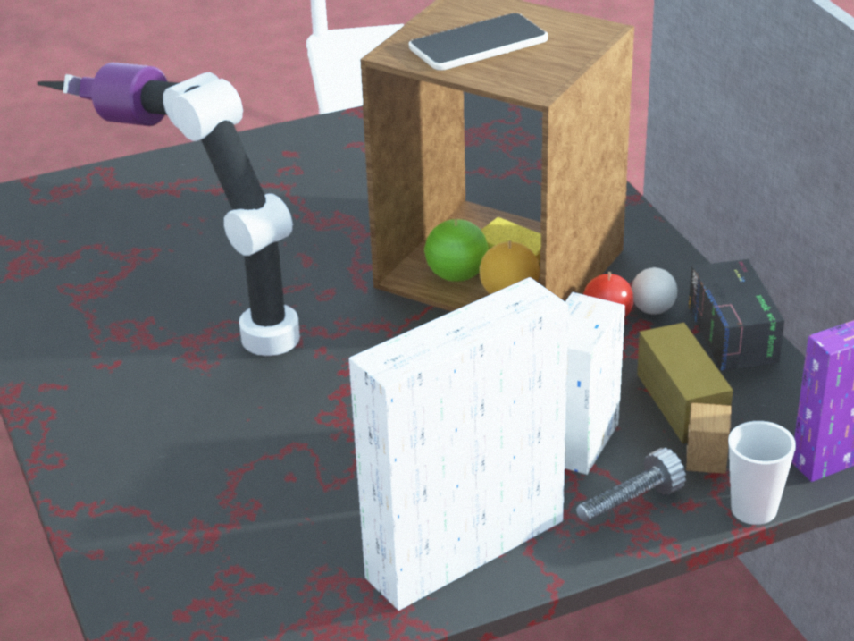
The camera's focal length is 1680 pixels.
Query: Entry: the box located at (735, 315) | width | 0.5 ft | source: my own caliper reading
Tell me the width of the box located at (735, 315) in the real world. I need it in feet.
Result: 0.5 ft
